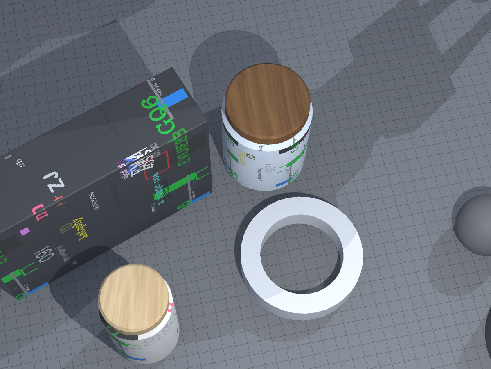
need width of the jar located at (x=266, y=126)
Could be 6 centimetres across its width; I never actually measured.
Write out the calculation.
Distance from the camera ≈ 80.5 cm
Opposite edges: (221, 126), (310, 126)
Apparent size = 310 − 221 = 89 px
Focal length ≈ 920 px
Actual size = distance from the camera × apparent size / focal length = 80.5 × 89 / 920 = 7.8 cm
